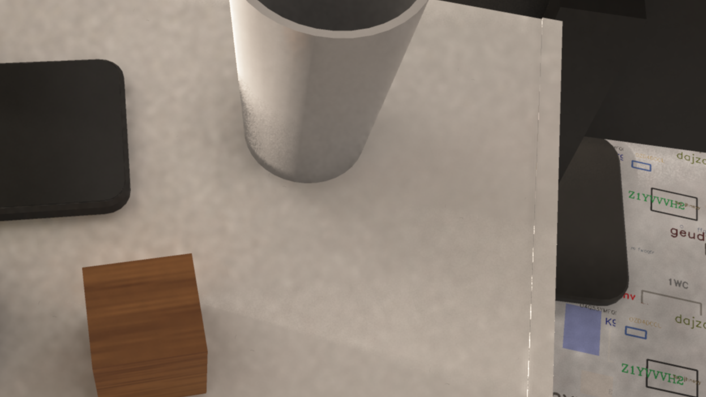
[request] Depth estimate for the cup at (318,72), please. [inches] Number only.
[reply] 13.8
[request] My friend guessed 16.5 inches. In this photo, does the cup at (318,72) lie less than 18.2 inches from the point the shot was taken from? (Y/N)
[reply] Y
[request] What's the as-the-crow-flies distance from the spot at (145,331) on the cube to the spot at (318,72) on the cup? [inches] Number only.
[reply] 4
